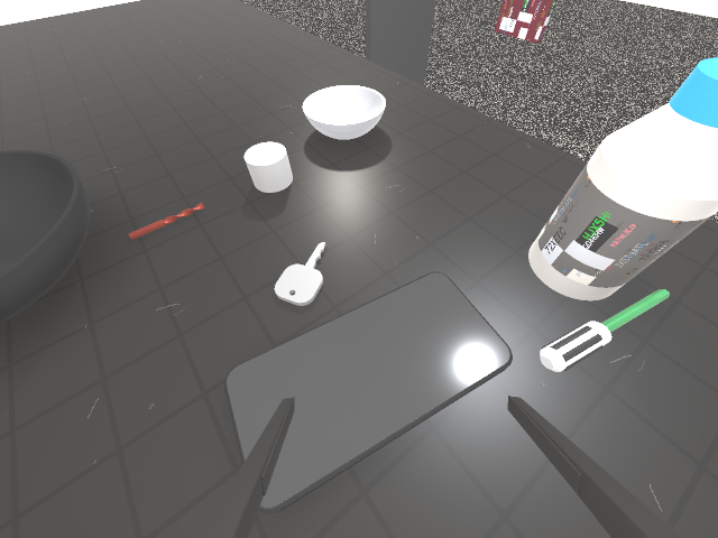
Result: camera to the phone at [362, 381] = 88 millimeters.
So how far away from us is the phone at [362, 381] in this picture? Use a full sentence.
The camera is separated from the phone at [362, 381] by 88 millimeters.
